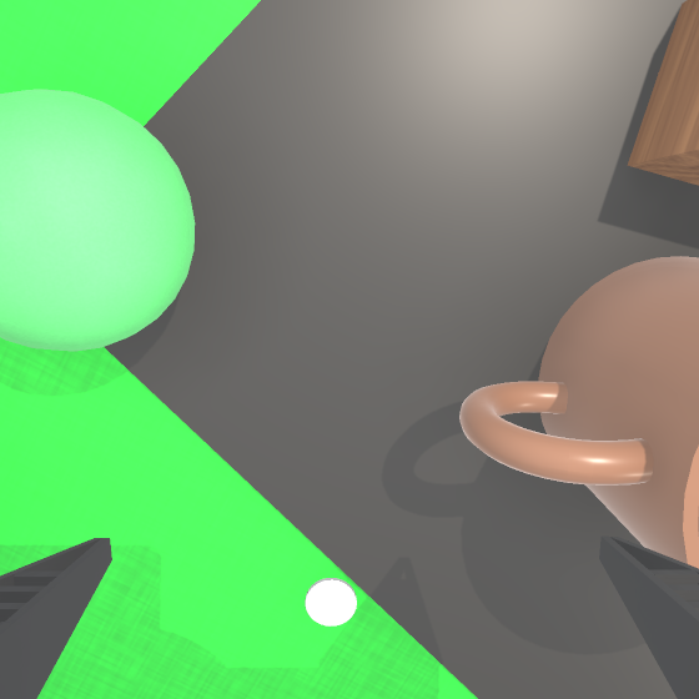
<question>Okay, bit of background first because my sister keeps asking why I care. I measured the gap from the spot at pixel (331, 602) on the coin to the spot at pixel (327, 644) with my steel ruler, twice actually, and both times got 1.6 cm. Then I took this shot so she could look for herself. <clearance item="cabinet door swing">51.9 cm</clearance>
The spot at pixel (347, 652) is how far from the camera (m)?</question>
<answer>0.187 metres</answer>
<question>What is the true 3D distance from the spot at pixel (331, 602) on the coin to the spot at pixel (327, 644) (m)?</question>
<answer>0.016 metres</answer>
